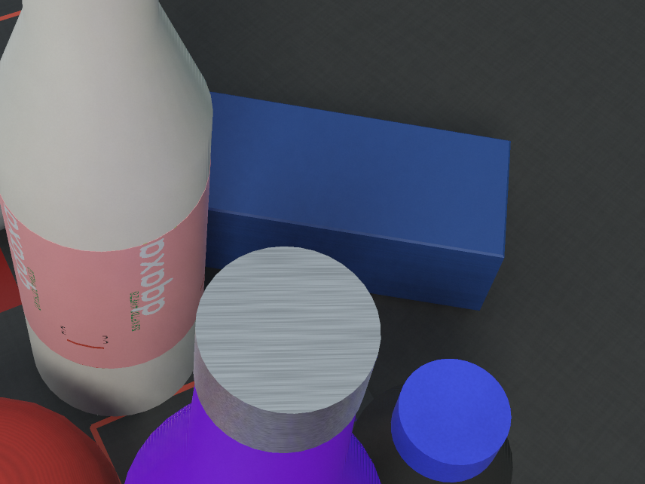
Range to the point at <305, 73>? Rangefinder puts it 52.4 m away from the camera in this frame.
Roughly 52.4 centimeters. The 52.4 m figure must have the wrong number or unit.
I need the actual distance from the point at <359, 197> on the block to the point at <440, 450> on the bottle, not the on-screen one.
~14 centimeters
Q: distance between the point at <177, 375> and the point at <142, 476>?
~16.3 centimeters
